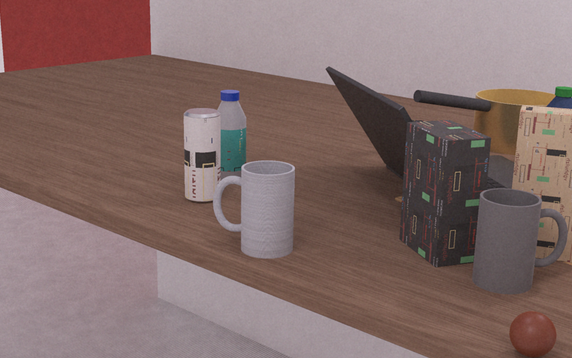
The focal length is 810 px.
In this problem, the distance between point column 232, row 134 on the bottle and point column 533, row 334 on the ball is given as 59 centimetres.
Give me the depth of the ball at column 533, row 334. 67.9 centimetres
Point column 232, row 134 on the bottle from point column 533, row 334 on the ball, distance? 59 centimetres
